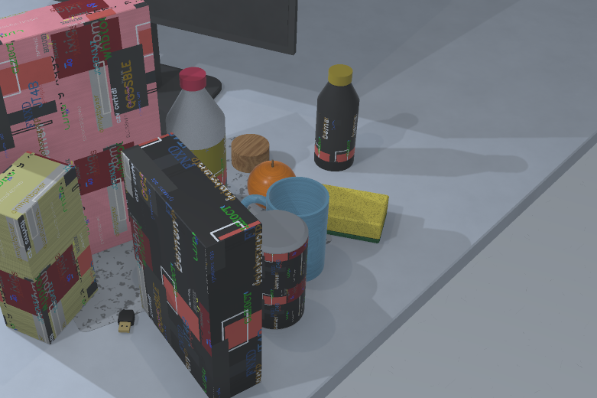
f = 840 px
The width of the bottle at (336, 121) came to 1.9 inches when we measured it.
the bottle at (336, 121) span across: 1.9 inches
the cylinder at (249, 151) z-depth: 41 inches
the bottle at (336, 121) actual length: 5.3 inches
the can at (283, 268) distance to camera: 31.4 inches
